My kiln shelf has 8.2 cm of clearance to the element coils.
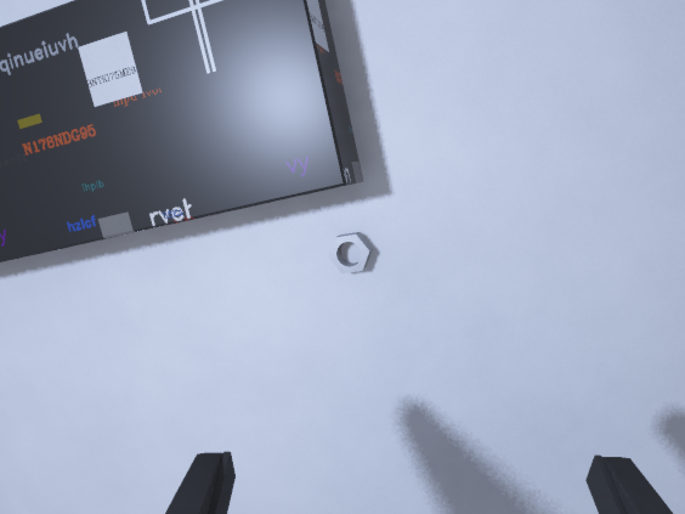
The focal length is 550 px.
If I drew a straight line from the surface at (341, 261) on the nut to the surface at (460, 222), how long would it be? 4.3 cm.
